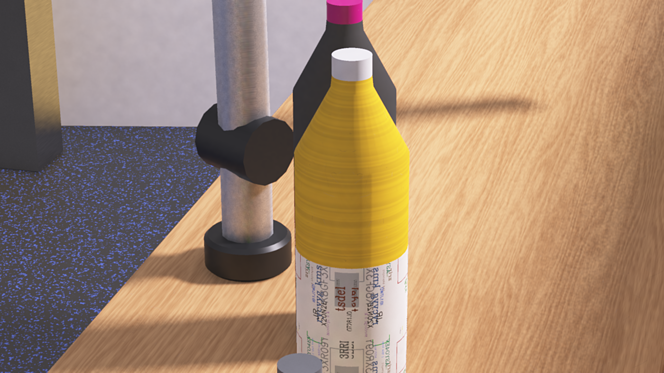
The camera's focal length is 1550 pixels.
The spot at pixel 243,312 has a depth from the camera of 1440 mm.
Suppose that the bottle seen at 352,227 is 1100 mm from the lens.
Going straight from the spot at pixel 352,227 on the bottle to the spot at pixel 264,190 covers 319 mm.
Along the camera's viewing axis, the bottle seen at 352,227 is 1100 mm out.
